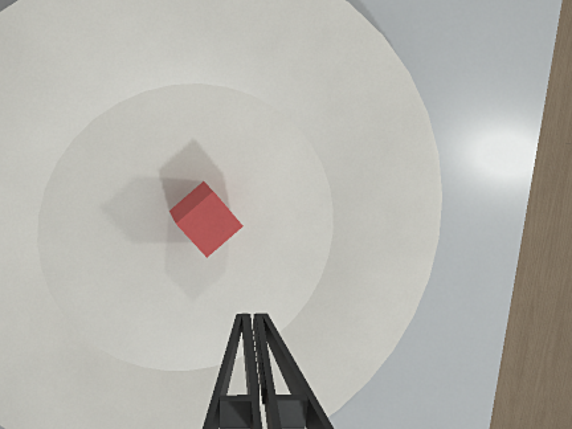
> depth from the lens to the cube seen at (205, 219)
About 212 mm.
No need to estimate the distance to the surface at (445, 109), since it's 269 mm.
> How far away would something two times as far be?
538 mm.
